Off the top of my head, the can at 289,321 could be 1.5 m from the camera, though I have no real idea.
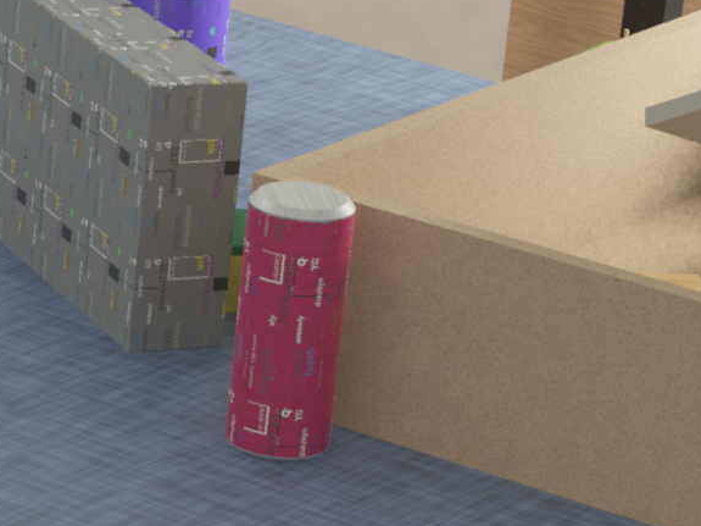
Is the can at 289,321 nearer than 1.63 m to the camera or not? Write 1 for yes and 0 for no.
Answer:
0
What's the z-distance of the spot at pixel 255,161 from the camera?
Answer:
About 2.54 m
